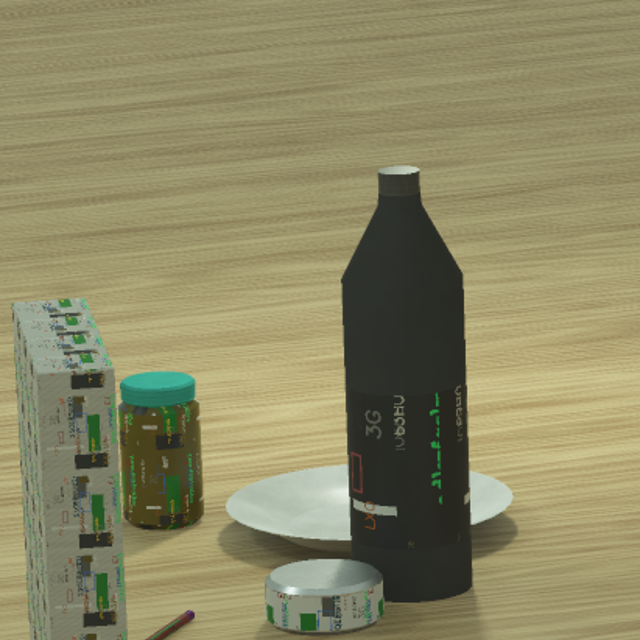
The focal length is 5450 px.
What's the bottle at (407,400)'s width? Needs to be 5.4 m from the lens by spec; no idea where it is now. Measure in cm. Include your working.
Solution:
Depth ≈ 393.4 cm
Edges: (346, 386), (466, 382)
Apparent size = sqrt((466 - 346)^2 + (386 - 382)^2) = 120 px
Physical size = depth * apparent size / focal length = 393.4 * 120 / 5450 = 8.7 cm
